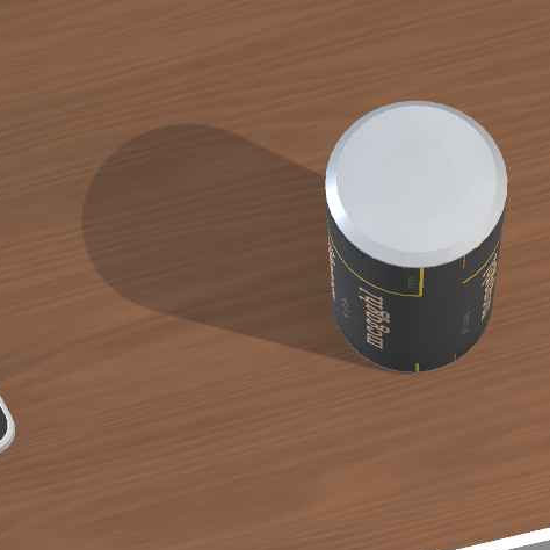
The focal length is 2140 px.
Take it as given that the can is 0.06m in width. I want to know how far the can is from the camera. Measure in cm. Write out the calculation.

Real size ≈ 6.0 cm (your figure)
Opposite edges: (328, 236), (500, 236)
Apparent size = 500 − 328 = 172 px
Distance = focal length × real size ÷ apparent size = 2140 × 6.0 ÷ 172 = 74.7 cm
